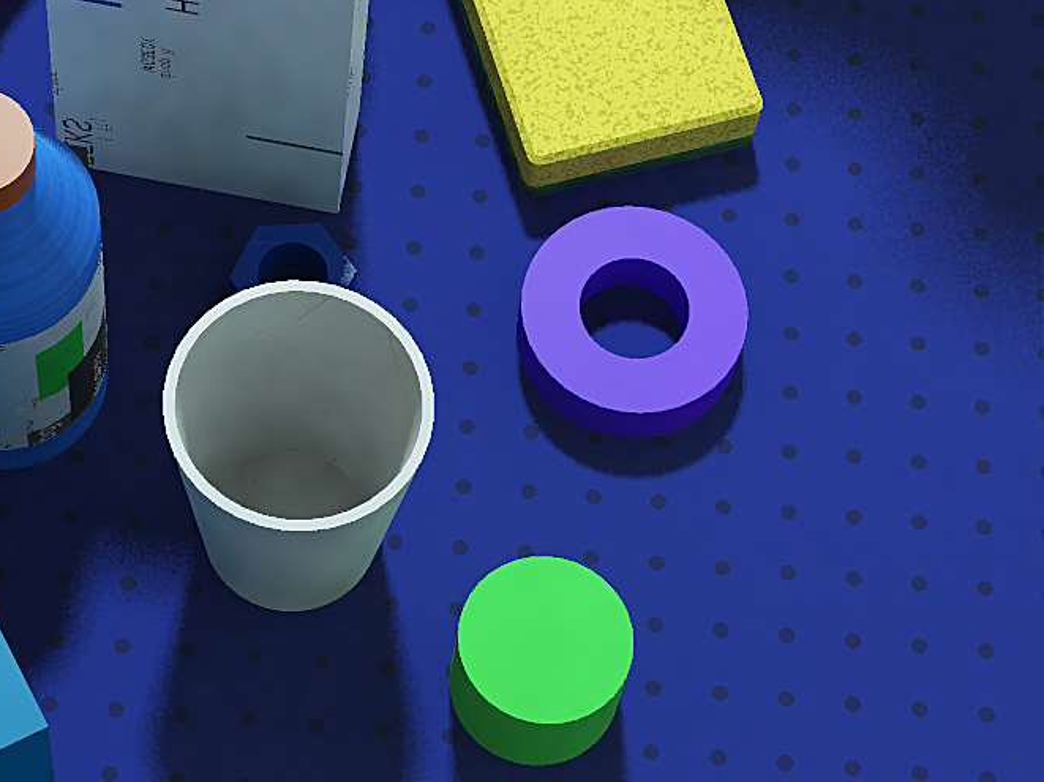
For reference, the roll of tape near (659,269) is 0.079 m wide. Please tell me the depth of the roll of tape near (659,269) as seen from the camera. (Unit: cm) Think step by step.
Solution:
Real span = 7.9 cm (from the question)
Opposite edges: (522, 295), (740, 349)
Span in pixels = √((740 − 522)² + (349 − 295)²) = 225 px
Focal length ≈ 3620 px
Depth = focal length × real span / span in pixels = 3620 × 7.9 / 225 = 127.1 cm
